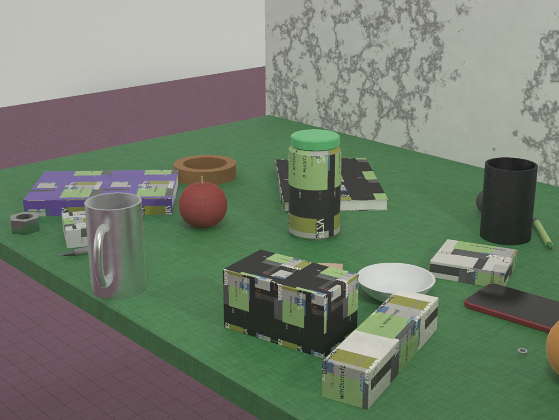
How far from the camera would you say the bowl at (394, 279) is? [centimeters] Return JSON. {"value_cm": 108.9}
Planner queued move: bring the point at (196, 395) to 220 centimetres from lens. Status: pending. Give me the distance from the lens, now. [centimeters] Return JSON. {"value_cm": 231.7}
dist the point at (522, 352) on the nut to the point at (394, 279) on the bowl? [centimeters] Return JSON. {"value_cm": 21.3}
